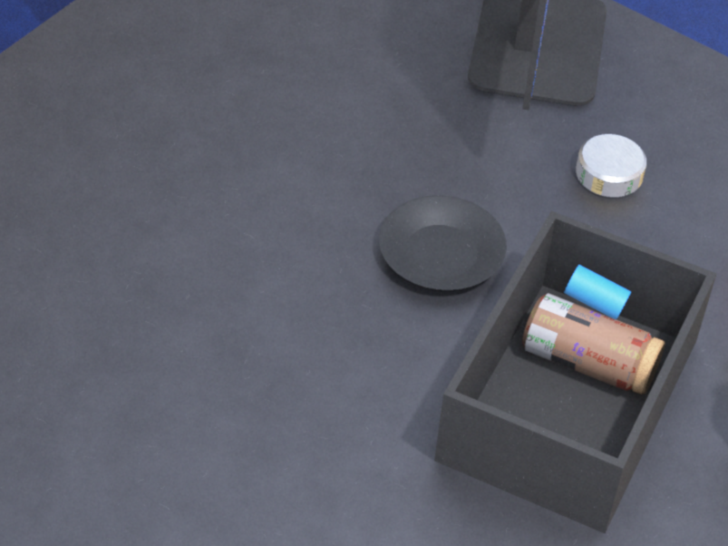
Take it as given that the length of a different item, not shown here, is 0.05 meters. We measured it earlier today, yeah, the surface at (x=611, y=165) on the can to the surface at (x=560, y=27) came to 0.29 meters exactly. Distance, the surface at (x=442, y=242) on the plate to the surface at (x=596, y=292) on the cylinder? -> 0.24 meters
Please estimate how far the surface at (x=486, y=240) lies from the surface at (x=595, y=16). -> 0.46 meters
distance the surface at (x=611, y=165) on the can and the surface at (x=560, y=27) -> 0.29 meters
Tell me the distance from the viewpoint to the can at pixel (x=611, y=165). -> 2.17 meters
